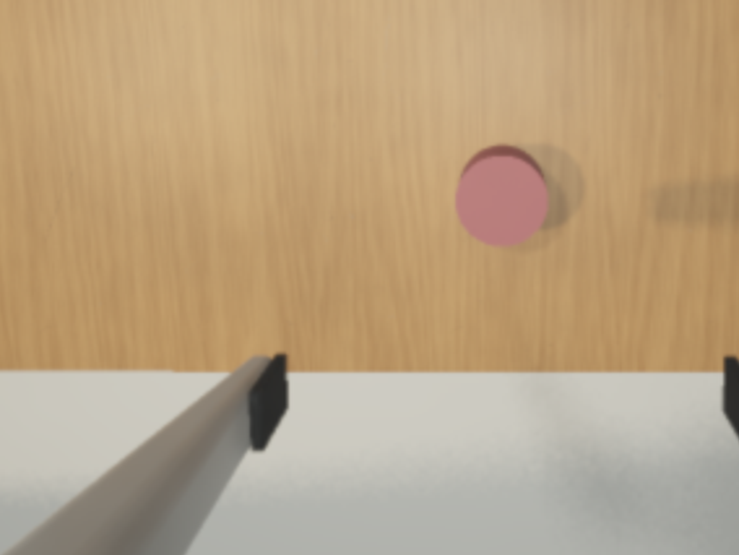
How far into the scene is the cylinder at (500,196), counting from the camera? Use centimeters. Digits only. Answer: 27.7
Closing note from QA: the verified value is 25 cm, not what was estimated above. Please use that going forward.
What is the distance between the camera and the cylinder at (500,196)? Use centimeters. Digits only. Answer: 25
